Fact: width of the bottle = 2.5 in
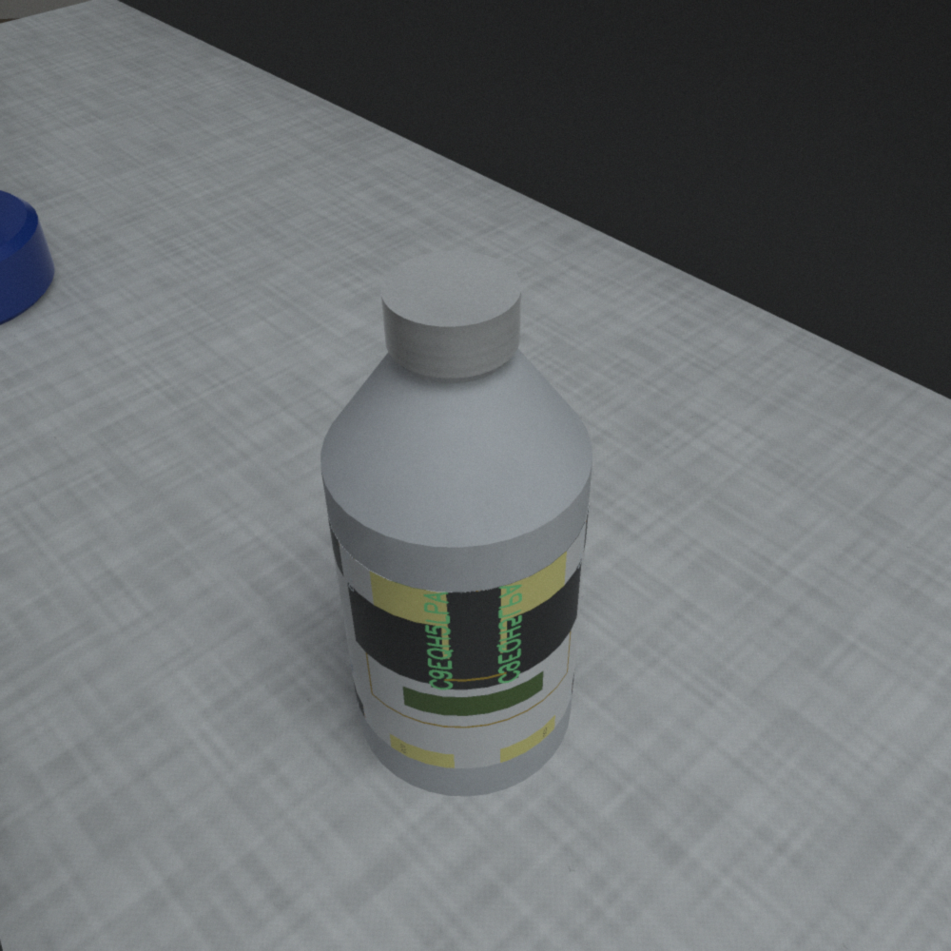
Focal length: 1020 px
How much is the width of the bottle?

2.5 in

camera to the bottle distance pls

8.9 in

